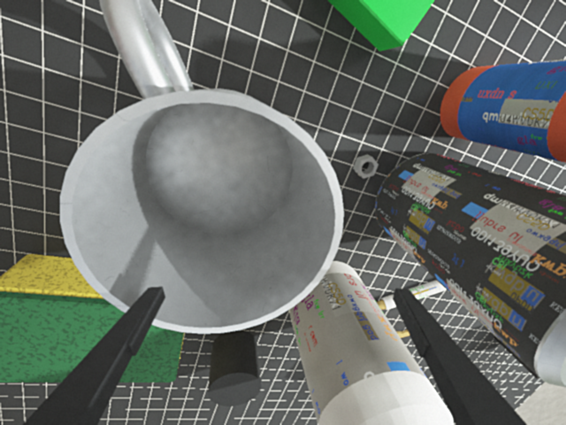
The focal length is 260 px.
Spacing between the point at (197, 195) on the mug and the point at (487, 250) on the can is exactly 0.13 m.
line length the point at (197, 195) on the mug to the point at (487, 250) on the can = 0.13 m
